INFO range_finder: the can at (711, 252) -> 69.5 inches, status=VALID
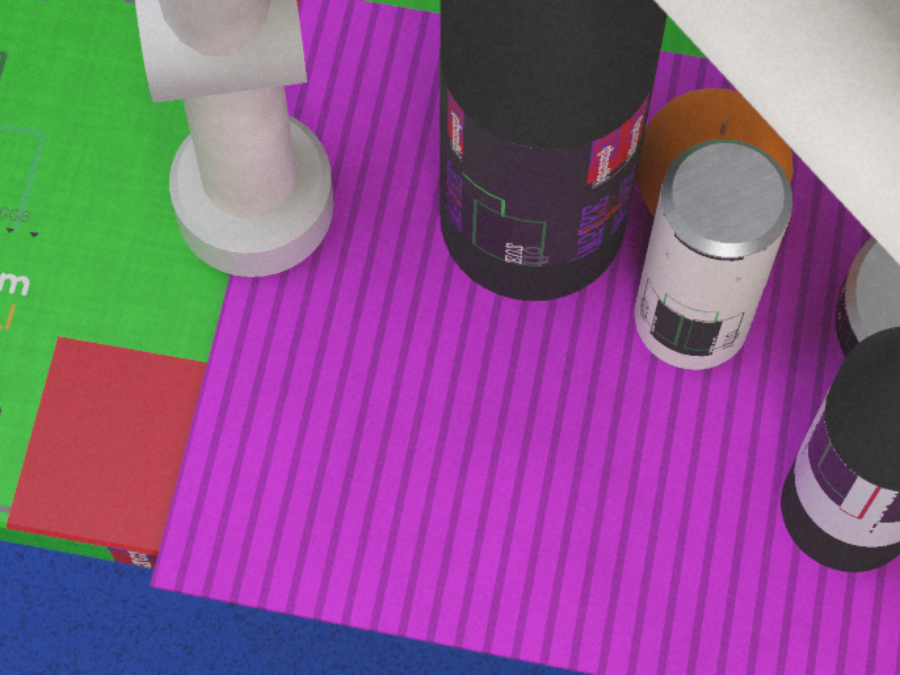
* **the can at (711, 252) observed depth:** 69.5 inches
